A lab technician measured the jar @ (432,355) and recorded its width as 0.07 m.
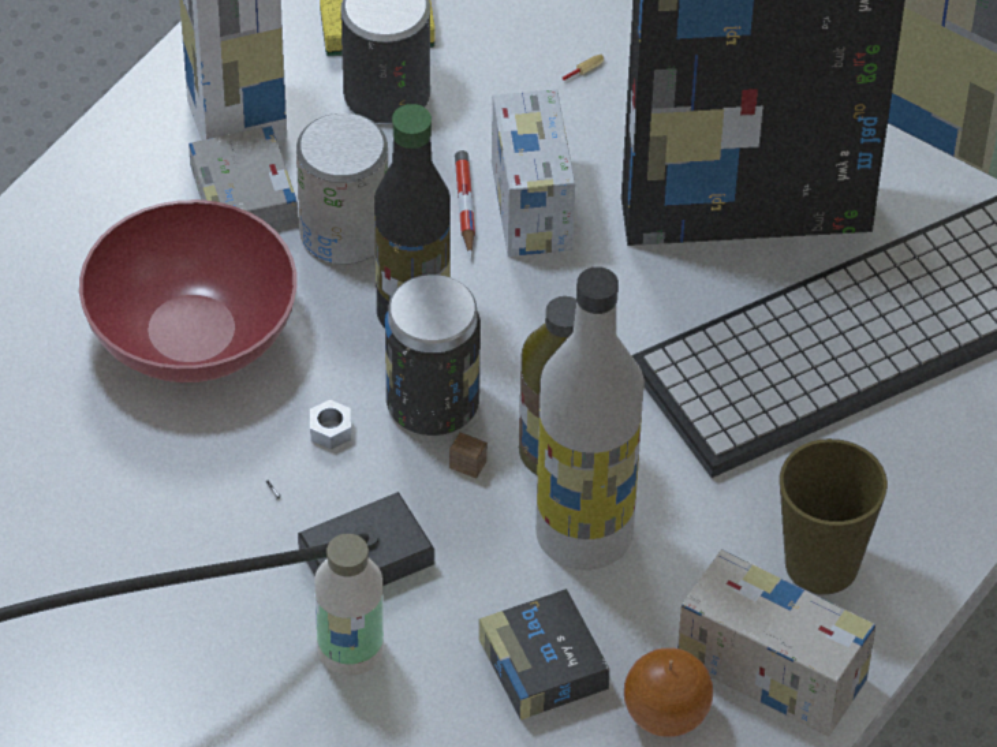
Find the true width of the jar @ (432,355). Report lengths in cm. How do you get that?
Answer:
Actual size = 7.0 cm (given)
So the width is 7.0 cm.
